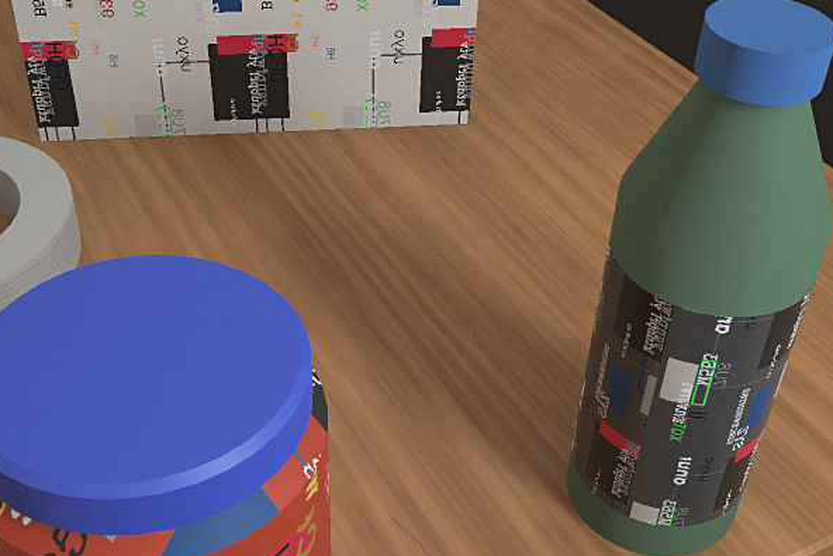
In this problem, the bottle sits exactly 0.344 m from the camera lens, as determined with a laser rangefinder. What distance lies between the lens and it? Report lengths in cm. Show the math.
Depth = 34.4 cm (as stated)
So the depth is 34.4 cm.
